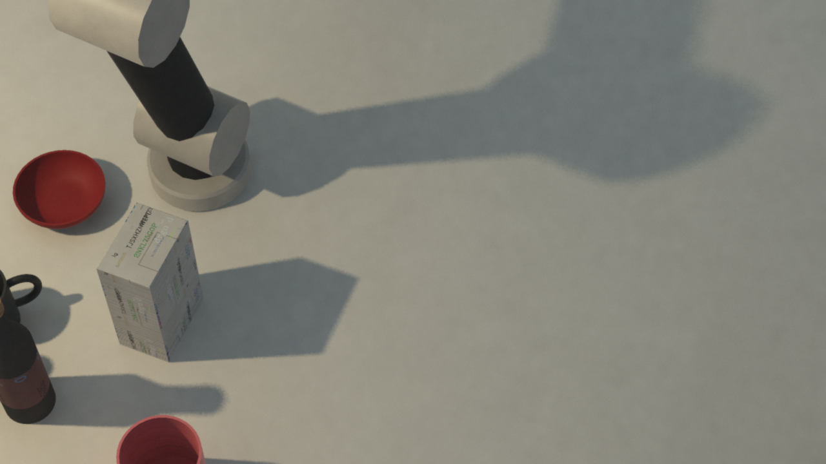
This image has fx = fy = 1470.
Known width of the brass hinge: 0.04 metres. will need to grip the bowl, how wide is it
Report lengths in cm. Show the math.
Distance ≈ 185.5 cm
Opposite edges: (13, 189), (104, 189)
Span in pixels = 104 − 13 = 91 px
True span = distance × span in pixels ÷ focal length = 185.5 × 91 ÷ 1470 = 11.5 cm
